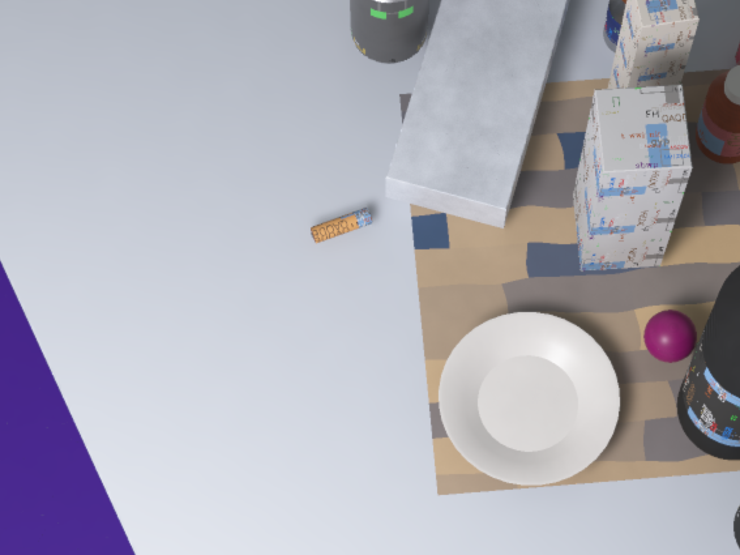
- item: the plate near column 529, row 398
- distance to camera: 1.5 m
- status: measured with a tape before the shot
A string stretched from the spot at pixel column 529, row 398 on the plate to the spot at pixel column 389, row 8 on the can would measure 0.27 m.
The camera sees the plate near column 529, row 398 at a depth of 1.5 m.
